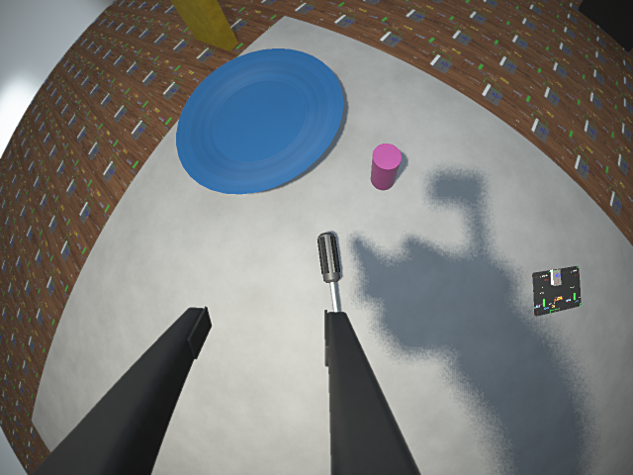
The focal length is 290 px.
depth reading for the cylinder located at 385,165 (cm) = 26.7
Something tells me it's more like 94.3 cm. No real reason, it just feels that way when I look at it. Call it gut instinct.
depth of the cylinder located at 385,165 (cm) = 26.7
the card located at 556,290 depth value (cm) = 27
